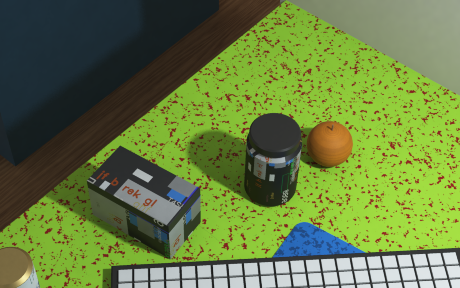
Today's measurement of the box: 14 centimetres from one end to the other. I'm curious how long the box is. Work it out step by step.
Real span = 14.0 cm (from the question)
So the length is 14.0 cm.
